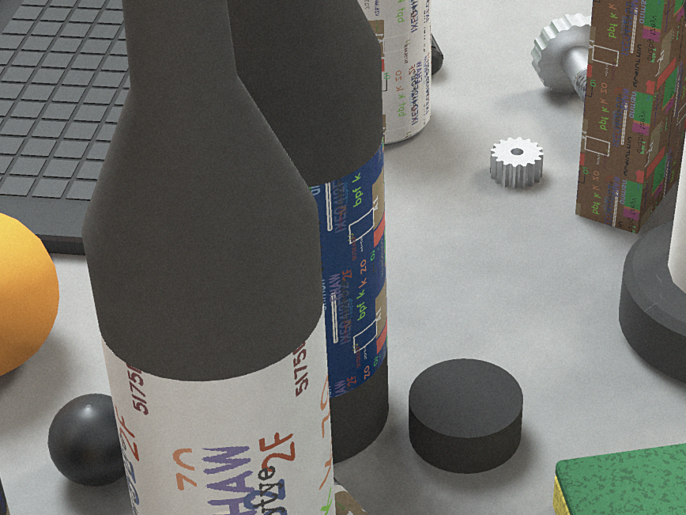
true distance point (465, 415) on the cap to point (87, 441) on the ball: 0.161 metres
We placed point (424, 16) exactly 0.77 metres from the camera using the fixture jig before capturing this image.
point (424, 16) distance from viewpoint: 0.77 metres
